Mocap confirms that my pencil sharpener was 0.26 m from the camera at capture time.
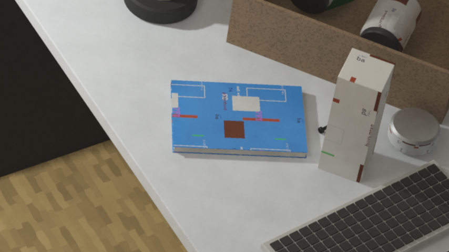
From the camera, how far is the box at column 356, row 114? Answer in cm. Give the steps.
Actual size ≈ 8.3 cm
Edges: (330, 109), (380, 121)
Size in pixels = √((380 - 330)² + (121 - 109)²) = 51 px
Focal length ≈ 1950 px
Distance = focal length · actual size / size in pixels = 1950 · 8.3 / 51 = 317.4 cm
